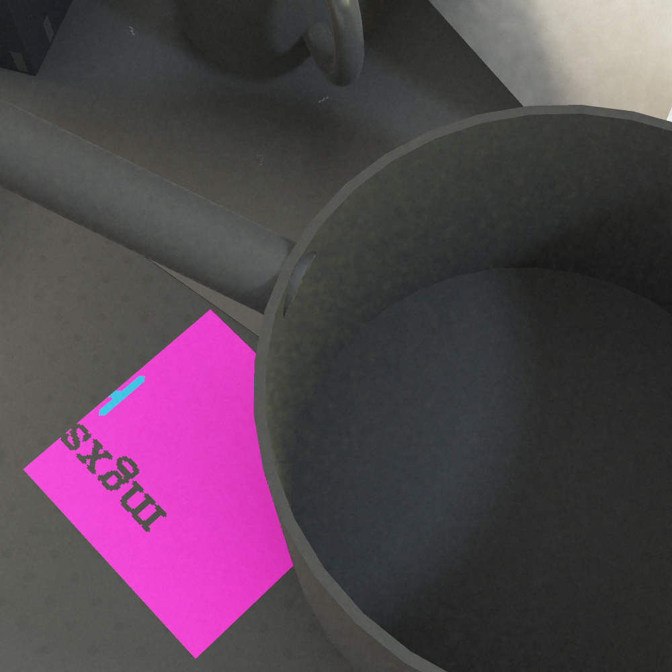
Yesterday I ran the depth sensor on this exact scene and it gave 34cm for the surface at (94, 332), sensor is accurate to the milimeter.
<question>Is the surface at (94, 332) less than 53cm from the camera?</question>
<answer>yes</answer>
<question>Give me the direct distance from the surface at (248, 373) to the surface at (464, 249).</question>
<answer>approx. 7cm</answer>
